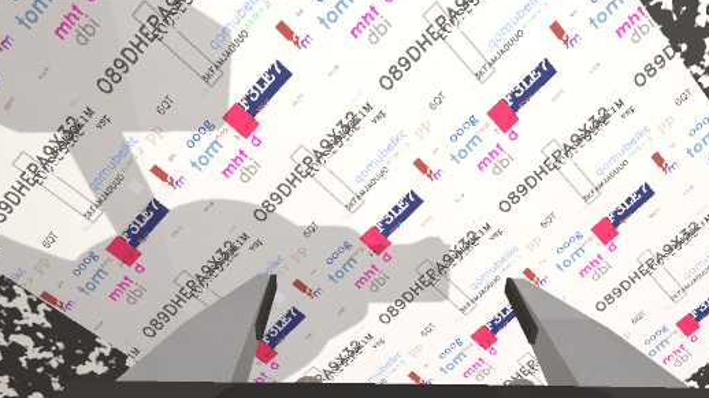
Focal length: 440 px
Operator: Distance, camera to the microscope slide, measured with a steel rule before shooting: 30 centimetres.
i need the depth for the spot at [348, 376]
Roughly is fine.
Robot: 17 centimetres.
